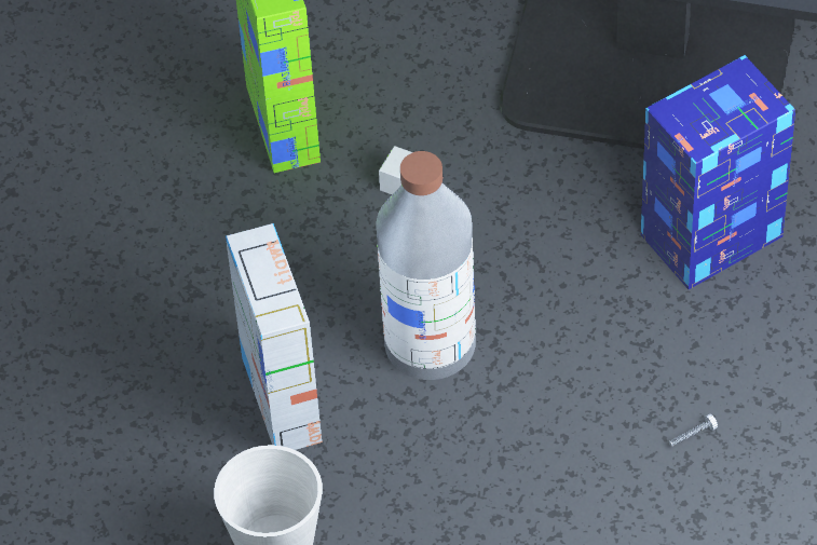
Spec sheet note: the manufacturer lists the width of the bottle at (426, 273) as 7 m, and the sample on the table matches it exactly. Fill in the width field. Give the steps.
7 m can't be right, so I'll go by the picture.
Distance ~ 236.7 cm
Edge pixels: (379, 268), (472, 262)
Size in the image = sqrt((472 - 379)**2 + (268 - 262)**2) = 93 px
Focal length ~ 3260 px
True size = distance * size in the image / focal length = 236.7 * 93 / 3260 = 6.8 cm
